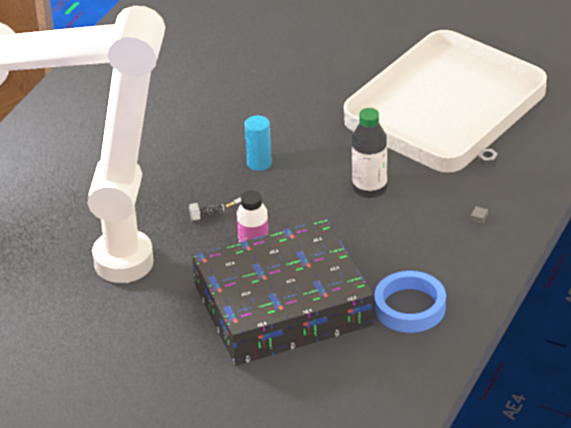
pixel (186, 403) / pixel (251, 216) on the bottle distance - 1ft
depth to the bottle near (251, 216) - 8.9ft
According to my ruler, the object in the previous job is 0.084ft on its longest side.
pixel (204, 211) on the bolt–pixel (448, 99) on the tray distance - 1.5ft
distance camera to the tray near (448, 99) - 9.9ft
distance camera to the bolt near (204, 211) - 9.2ft
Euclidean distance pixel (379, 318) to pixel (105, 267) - 1.3ft
